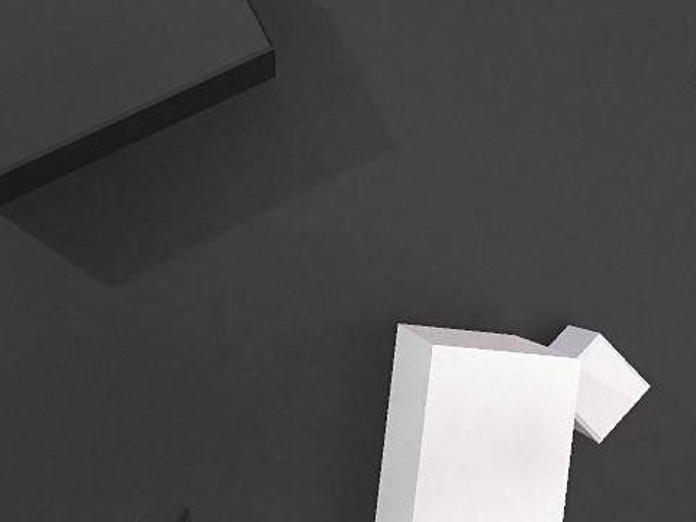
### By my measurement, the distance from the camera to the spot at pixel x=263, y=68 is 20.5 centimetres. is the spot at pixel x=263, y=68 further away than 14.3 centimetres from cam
Yes.

